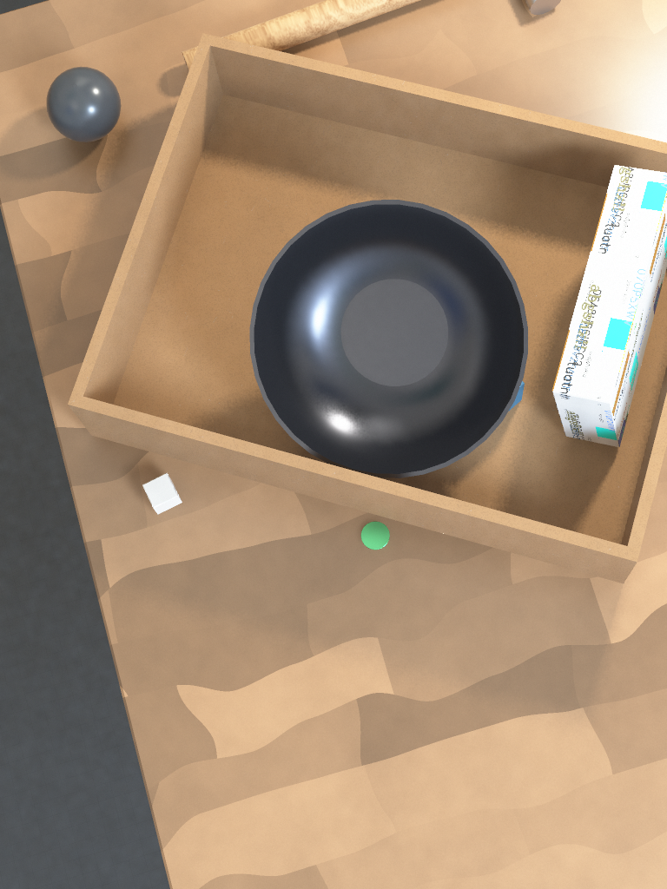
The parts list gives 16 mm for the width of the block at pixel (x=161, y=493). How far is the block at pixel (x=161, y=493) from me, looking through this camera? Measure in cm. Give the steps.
Real size: about 1.6 cm (your figure)
Edge pixels: (149, 499), (175, 487)
Size in the image = sqrt((175 - 149)^2 + (499 - 487)^2) = 29 px
Focal length: about 1500 px
Distance = focal length * real size / size in the image = 1500 * 1.6 / 29 = 82.8 cm
